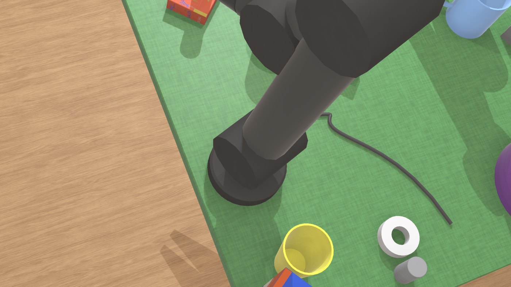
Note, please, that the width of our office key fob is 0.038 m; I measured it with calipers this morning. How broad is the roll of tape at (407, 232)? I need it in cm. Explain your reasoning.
Depth: about 119.2 cm
Endpoints: (381, 248), (415, 225)
Apparent span = sqrt((415 - 381)^2 + (248 - 225)^2) = 41 px
Focal length: about 710 px
True span = depth * apparent span / focal length = 119.2 * 41 / 710 = 6.9 cm
